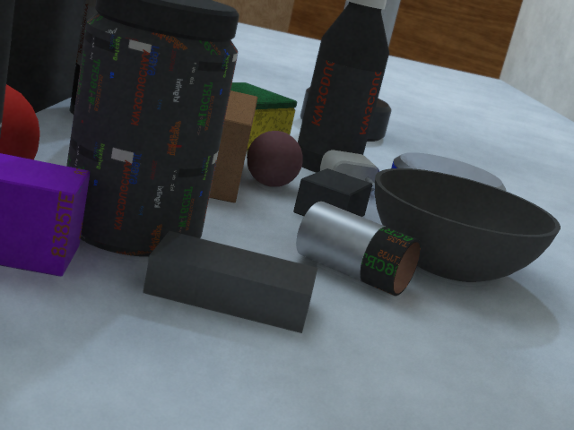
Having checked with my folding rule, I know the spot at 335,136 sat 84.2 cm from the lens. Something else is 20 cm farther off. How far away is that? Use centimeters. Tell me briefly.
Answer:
That comes to 104.2 cm.
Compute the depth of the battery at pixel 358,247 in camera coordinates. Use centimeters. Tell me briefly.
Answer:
It's 57.4 cm away.
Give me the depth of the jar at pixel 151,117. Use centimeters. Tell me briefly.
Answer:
51.1 cm from the camera.
